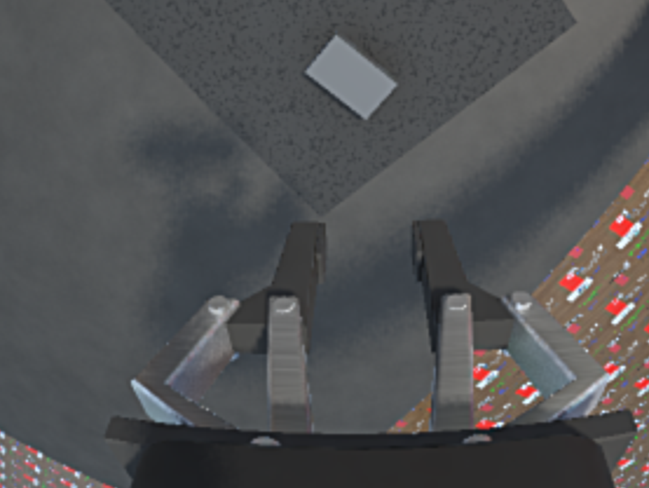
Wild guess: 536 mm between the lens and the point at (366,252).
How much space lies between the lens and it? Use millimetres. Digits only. 481
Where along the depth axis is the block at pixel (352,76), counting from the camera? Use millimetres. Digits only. 366
